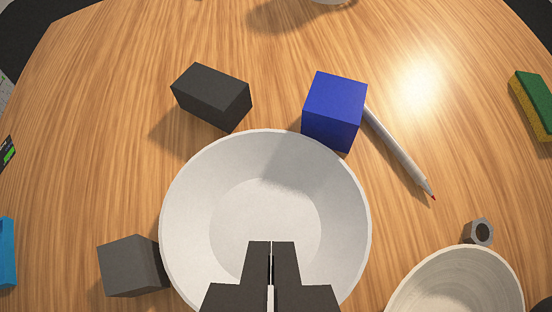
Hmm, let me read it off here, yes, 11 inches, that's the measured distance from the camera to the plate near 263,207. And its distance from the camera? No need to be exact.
11 inches
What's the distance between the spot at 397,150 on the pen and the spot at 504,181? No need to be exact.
7 inches
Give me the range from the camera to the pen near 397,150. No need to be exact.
12 inches
